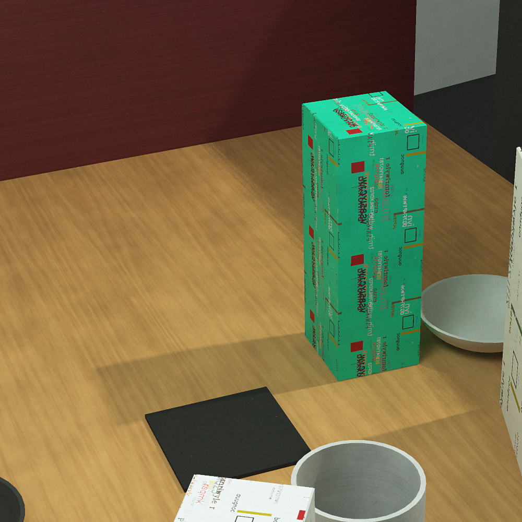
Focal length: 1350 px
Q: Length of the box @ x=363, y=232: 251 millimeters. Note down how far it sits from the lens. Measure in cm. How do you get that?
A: Actual size = 25.1 cm (from the question)
Endpoints: (363, 94), (367, 374)
Apparent size = sqrt((367 - 363)**2 + (374 - 94)**2) = 280 px
Depth = focal length * actual size / apparent size = 1350 * 25.1 / 280 = 121.0 cm
